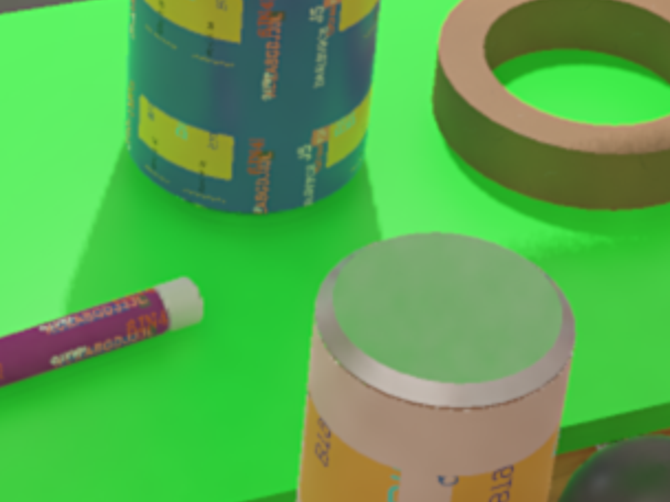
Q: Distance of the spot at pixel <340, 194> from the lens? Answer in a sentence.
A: I'd estimate 87.3 centimeters.
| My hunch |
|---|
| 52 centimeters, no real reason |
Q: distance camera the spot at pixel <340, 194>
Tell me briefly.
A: Approximately 87.3 centimeters.
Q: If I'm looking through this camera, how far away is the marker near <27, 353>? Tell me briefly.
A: Estimated at 78.5 centimeters.
